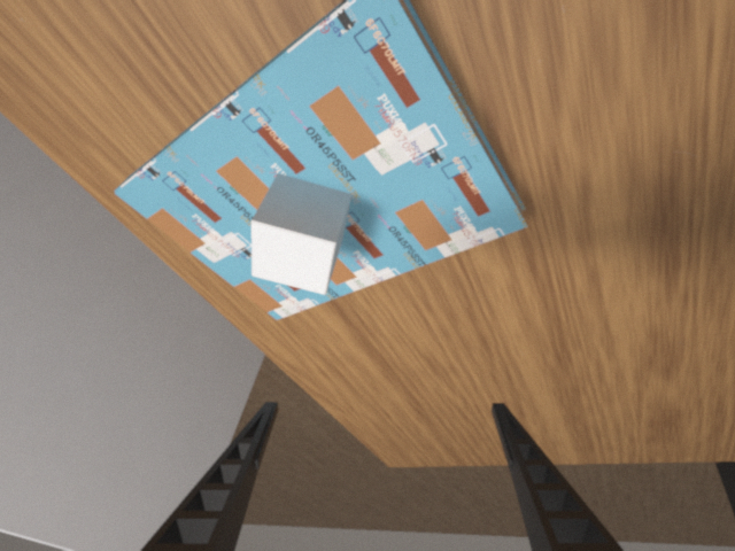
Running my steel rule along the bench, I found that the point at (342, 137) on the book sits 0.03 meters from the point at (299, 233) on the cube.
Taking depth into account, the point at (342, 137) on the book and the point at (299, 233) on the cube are 0.03 meters apart.
